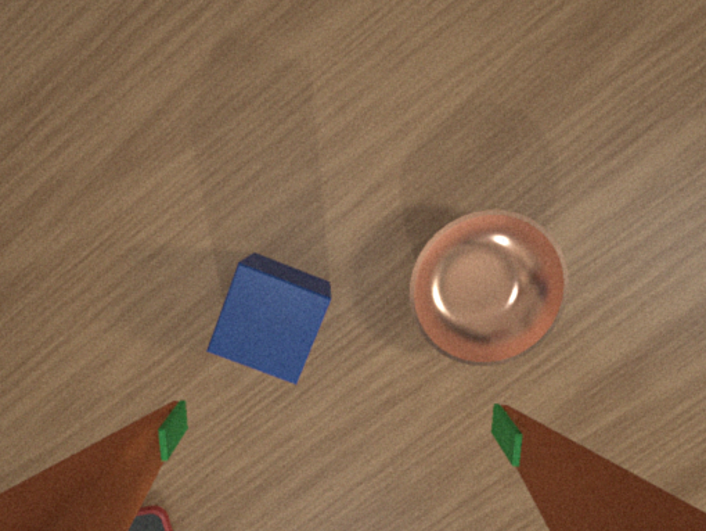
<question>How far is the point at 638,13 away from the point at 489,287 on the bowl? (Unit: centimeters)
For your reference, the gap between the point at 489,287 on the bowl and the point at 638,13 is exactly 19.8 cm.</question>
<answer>It comes to 19.8 cm.</answer>
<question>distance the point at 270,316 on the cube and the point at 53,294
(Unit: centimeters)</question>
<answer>Straight line: 17.4 cm.</answer>
